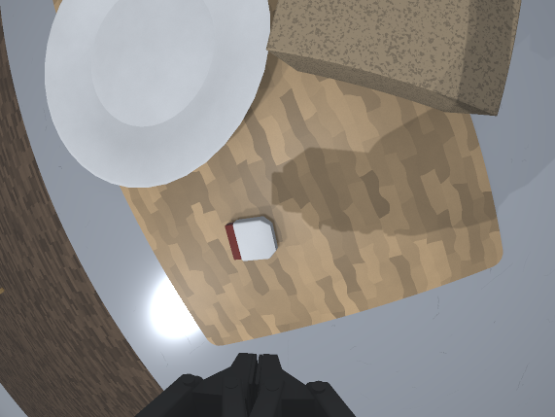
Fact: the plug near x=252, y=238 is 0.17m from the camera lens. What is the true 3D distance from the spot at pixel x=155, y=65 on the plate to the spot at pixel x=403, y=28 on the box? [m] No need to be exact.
0.13
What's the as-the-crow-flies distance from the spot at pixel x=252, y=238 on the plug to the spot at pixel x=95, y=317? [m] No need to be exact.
1.22
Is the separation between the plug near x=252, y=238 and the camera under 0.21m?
Yes.
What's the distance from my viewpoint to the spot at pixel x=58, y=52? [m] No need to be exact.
0.16
